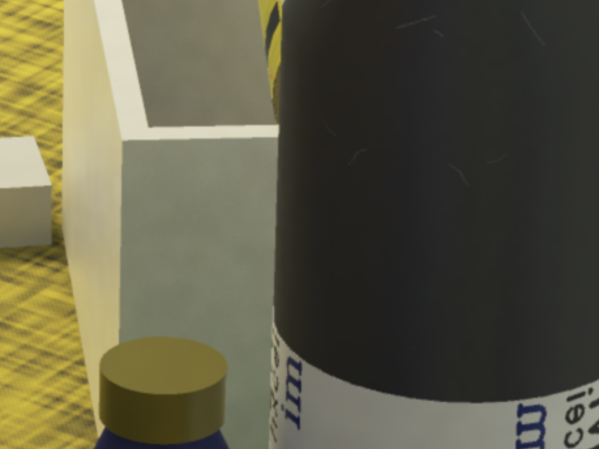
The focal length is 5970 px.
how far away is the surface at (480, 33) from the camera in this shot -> 1.34 metres.
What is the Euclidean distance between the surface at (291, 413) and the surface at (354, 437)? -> 0.02 metres.
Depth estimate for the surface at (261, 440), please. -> 1.62 metres.
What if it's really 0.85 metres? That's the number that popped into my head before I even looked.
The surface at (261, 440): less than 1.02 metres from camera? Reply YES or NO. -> NO.
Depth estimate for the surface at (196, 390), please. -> 1.38 metres.
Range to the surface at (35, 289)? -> 1.77 metres.
